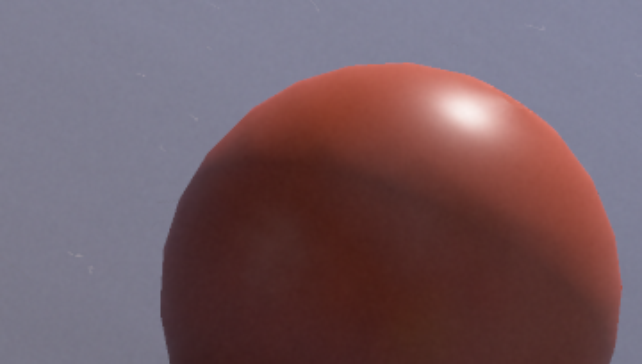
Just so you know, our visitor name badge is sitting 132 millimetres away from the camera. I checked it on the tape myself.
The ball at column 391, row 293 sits 362 millimetres from the camera.
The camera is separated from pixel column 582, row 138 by 690 millimetres.
